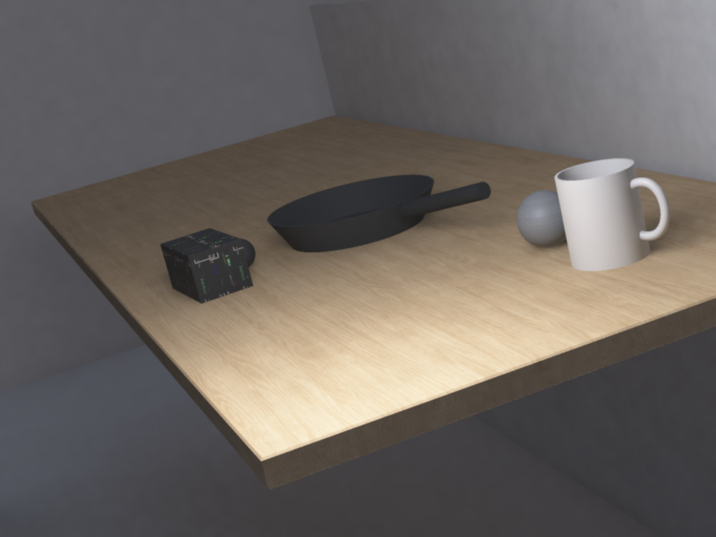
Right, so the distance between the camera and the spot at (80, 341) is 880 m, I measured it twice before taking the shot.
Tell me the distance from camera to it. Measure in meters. 880 m can't be right. It looks like about 3.81 m.
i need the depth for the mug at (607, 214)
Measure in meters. 1.37 m.
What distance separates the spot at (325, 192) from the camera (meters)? 1.93 m.
